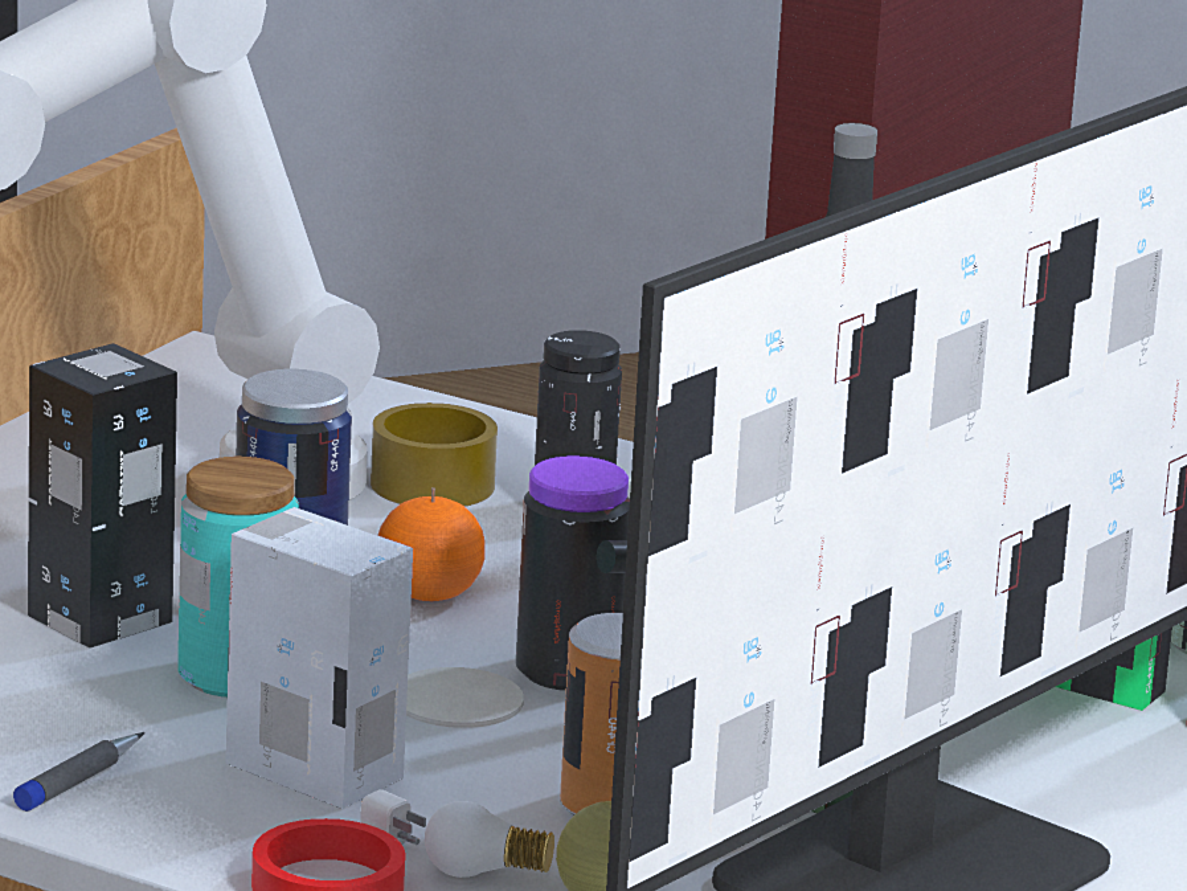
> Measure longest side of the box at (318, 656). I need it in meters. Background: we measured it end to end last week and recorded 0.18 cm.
About 0.18 m, going by the photo. Is 0.18 cm a typo?
